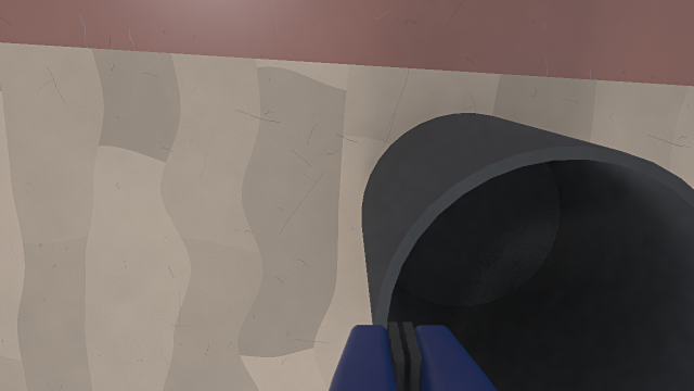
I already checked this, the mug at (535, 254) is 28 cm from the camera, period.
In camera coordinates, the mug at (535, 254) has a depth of 28 cm.
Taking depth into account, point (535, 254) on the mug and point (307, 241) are 12 cm apart.
